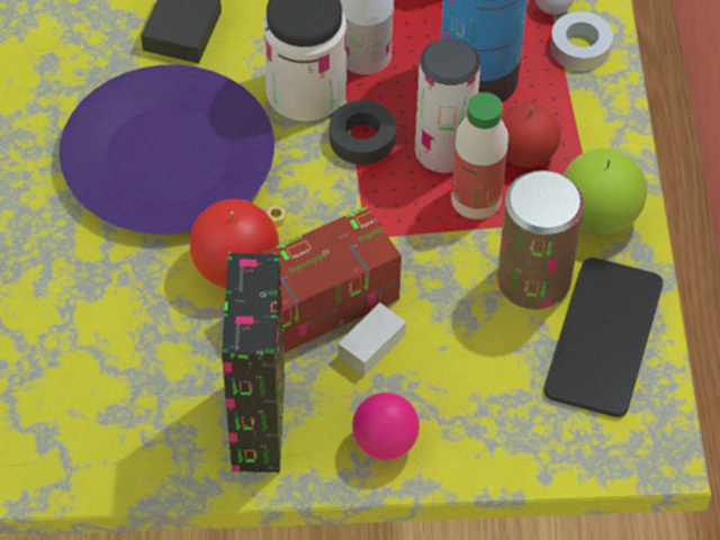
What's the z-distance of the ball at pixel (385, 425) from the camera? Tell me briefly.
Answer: About 1.68 metres from the camera.
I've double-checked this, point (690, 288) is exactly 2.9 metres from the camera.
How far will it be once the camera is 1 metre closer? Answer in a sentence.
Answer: Going by the figure you gave, it's 1.9 metres.
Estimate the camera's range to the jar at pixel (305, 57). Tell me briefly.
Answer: 1.82 metres from the camera.
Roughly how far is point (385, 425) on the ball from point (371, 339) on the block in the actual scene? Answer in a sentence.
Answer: It comes to 0.11 metres.
